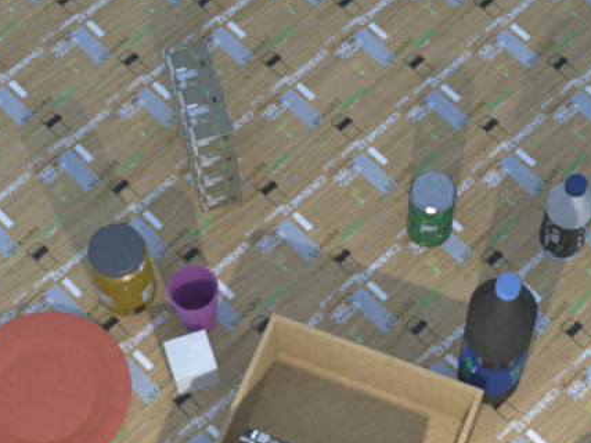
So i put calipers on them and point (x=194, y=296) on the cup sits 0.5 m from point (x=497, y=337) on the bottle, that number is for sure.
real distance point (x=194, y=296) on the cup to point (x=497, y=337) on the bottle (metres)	0.5
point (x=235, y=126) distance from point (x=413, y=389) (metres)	0.5
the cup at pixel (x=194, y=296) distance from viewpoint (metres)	2.4
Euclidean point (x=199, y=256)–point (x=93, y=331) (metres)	0.2
